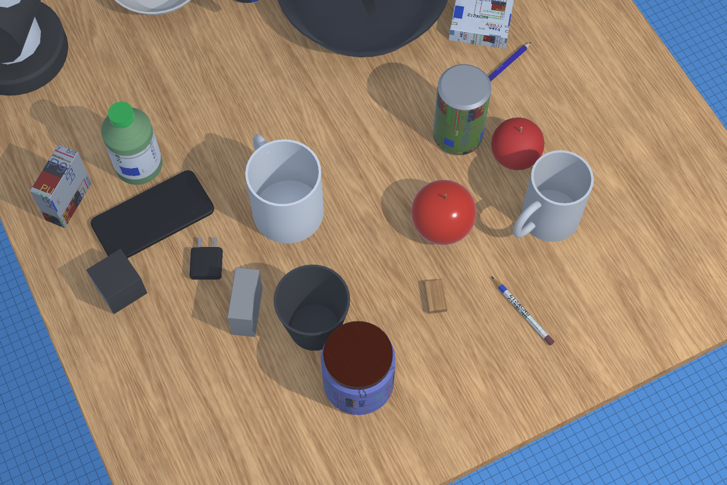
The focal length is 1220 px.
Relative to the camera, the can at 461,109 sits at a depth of 1.48 m.
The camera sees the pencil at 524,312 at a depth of 1.49 m.
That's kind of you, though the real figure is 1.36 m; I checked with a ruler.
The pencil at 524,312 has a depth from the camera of 1.36 m.
